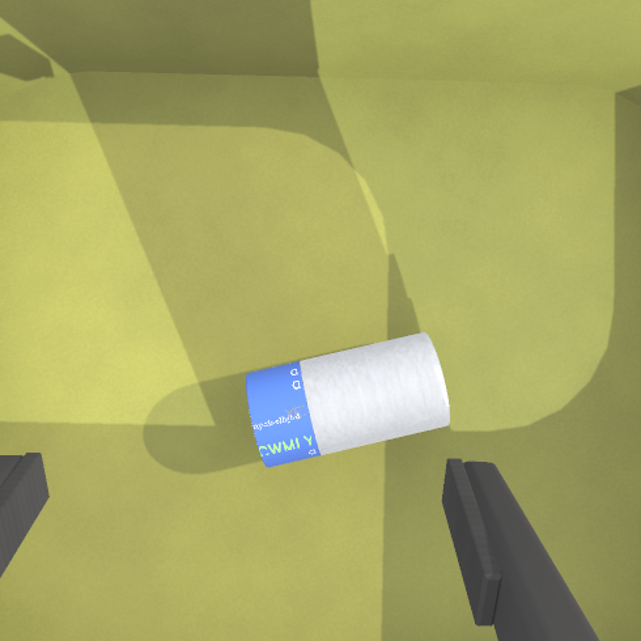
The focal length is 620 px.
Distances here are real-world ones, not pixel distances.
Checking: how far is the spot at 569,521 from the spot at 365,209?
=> roughly 10.9 centimetres
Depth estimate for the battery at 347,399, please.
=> roughly 15.5 centimetres
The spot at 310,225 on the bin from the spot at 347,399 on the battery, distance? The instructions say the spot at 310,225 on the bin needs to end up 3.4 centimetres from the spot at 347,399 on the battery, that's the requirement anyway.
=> roughly 5.6 centimetres
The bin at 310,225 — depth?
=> roughly 18.3 centimetres
